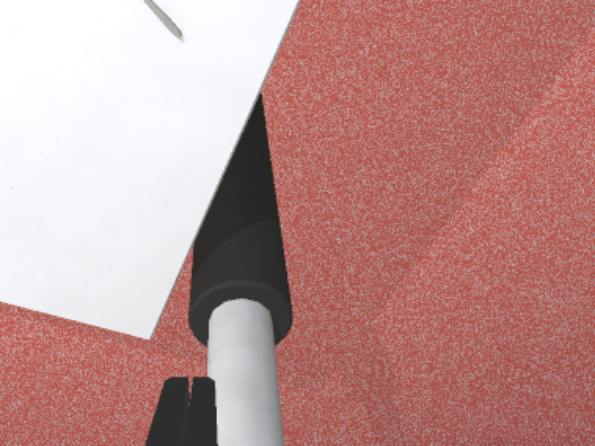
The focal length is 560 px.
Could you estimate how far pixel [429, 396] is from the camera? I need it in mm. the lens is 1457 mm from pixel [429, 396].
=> 1457 millimetres.
